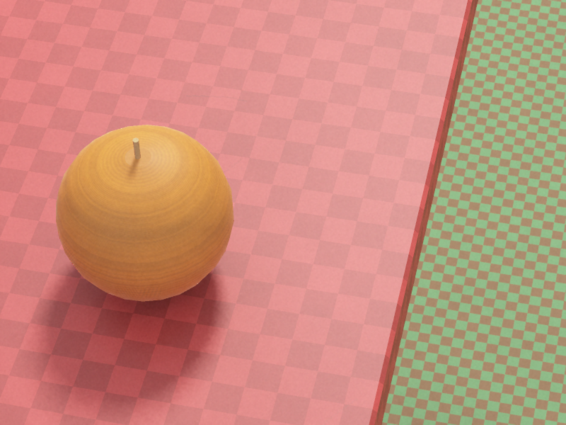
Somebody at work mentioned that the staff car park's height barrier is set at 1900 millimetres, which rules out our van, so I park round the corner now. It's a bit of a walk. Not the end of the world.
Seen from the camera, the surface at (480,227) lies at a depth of 1879 millimetres.
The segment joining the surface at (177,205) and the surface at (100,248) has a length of 36 millimetres.
